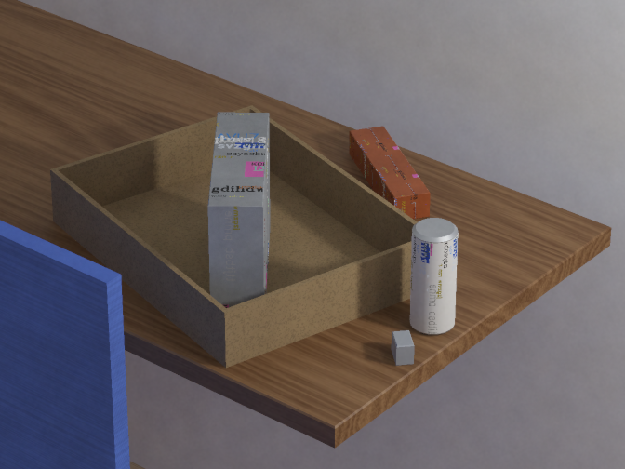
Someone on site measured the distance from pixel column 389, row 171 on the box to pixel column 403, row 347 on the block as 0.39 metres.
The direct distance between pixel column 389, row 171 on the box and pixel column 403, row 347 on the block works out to 0.39 metres.
